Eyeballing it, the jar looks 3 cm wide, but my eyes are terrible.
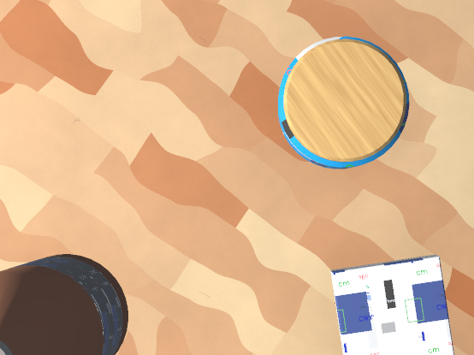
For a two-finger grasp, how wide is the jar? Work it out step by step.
Depth: about 96.5 cm
Endpoints: (278, 103), (408, 103)
Apparent span = 408 - 278 = 130 px
Focal length: about 1510 px
Physical span = depth * apparent span / focal length = 96.5 * 130 / 1510 = 8.3 cm
